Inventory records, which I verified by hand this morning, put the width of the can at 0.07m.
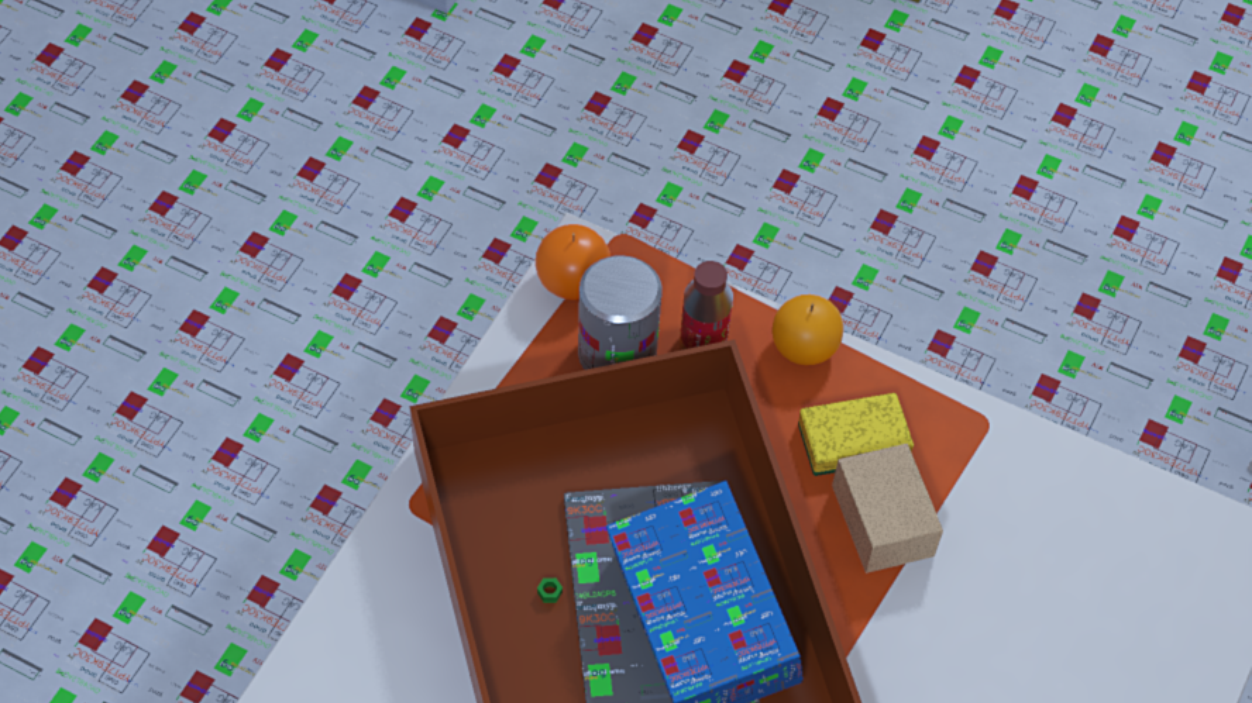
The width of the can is 0.07m.
